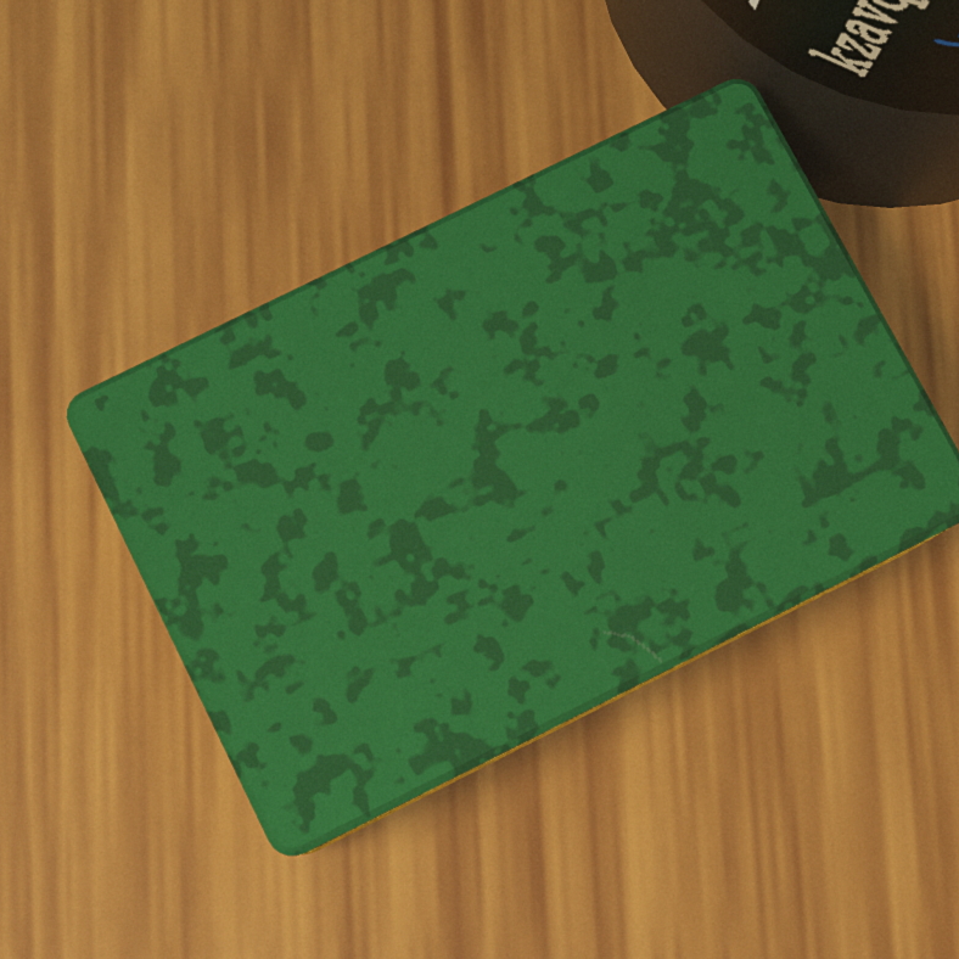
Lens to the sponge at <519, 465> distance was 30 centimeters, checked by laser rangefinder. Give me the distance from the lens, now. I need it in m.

Using the given value, 0.3 m.

